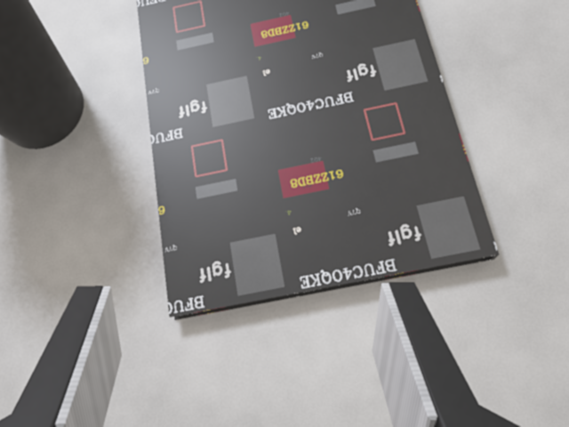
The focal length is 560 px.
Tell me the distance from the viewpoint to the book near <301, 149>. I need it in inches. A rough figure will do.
11
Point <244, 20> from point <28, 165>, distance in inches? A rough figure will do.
5
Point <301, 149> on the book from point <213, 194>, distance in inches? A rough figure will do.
2
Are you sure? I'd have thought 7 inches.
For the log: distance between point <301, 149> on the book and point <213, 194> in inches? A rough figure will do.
2
